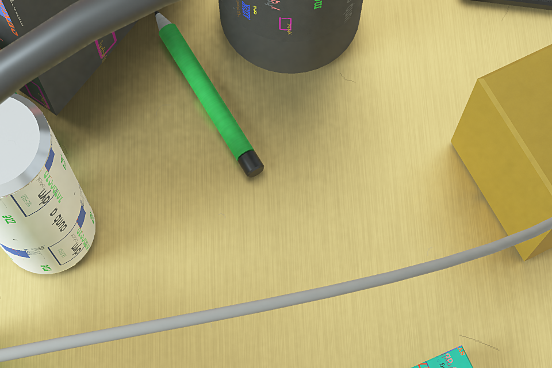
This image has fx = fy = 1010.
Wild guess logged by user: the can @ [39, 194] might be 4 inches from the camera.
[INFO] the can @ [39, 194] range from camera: 18 inches
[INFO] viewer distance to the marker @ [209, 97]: 23 inches
